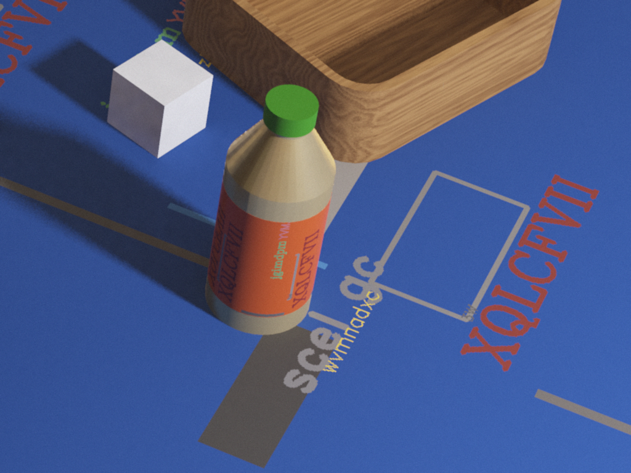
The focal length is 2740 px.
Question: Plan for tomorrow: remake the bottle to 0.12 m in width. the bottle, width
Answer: 0.06 m.

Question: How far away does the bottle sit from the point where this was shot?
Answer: 1.55 m.

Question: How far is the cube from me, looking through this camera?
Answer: 1.69 m.

